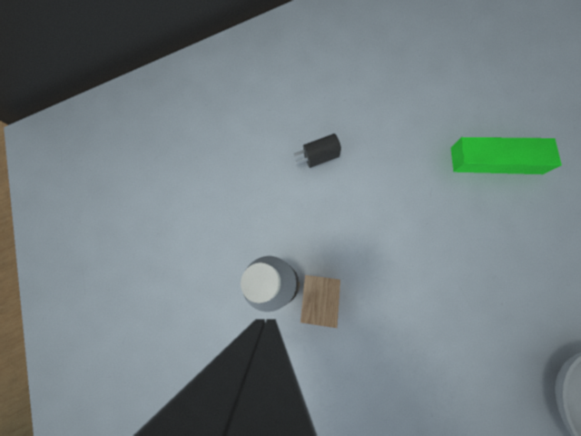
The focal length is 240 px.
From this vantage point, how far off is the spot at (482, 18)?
Roughly 38.5 cm.
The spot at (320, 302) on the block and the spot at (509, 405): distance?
Roughly 21.9 cm.
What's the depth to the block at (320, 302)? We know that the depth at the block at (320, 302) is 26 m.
That 26 m doesn't fit this picture. I'd estimate 26 cm.
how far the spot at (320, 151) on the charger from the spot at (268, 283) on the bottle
Roughly 19.4 cm.
